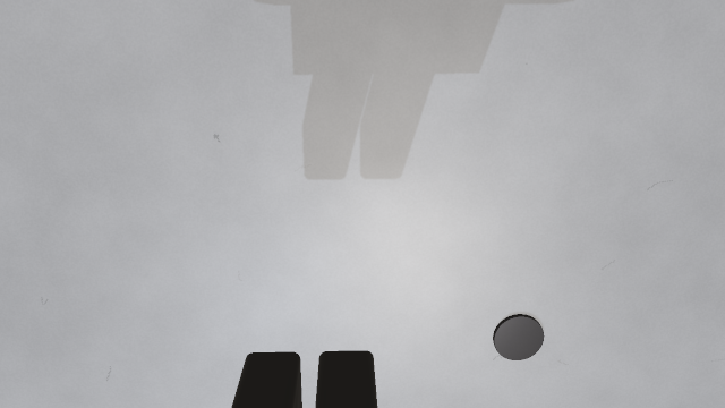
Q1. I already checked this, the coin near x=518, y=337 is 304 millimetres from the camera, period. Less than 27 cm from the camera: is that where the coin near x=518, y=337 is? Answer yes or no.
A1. No.

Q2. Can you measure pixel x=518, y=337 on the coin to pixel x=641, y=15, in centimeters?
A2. 15.8 cm.

